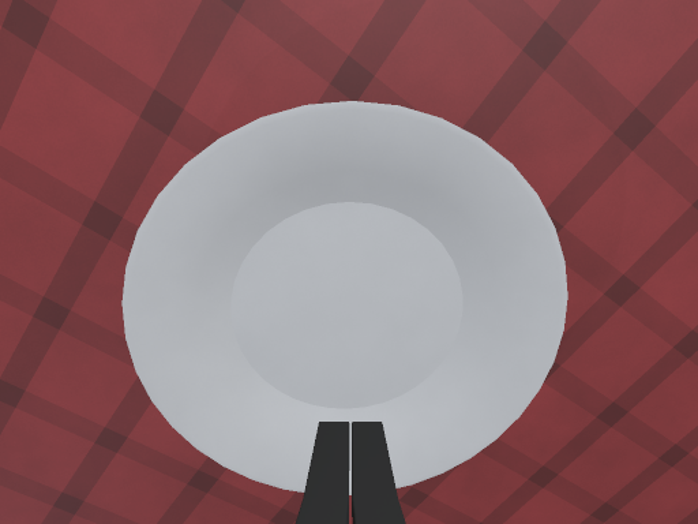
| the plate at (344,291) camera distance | 219 millimetres |
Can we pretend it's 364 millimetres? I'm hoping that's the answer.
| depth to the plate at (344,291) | 219 millimetres |
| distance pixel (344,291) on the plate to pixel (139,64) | 130 millimetres |
